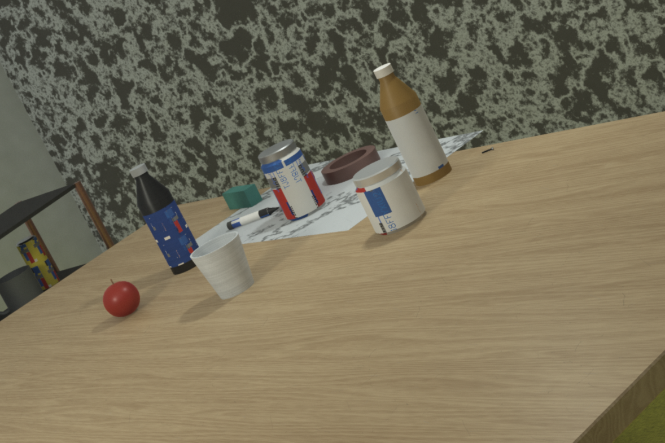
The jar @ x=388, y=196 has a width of 0.08 m.
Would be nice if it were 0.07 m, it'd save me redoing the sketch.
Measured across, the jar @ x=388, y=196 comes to 0.08 m.
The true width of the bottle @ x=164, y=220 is 0.06 m.
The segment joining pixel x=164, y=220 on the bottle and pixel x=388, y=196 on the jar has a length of 0.53 m.
